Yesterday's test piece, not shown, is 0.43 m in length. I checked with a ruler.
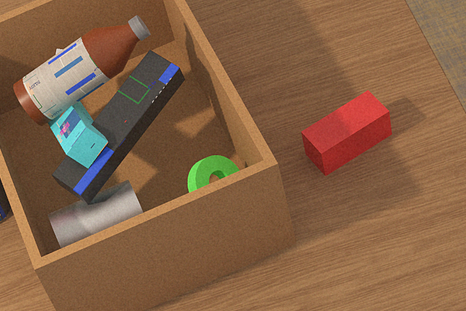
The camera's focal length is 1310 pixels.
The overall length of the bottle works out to 0.18 m.
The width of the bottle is 0.06 m.
